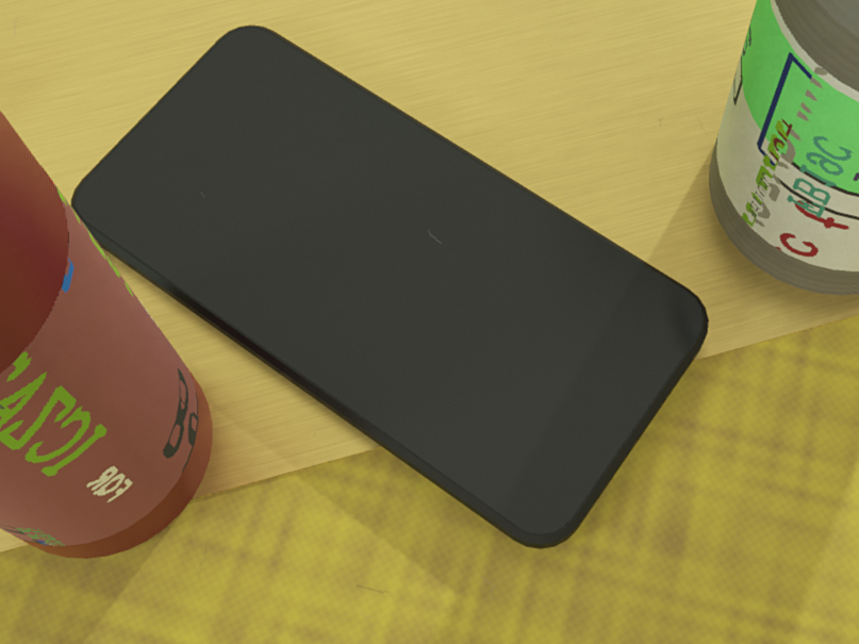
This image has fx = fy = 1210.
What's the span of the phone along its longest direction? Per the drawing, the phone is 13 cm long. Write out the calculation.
Real size = 13.0 cm (as stated)
Answer: 13.0 cm
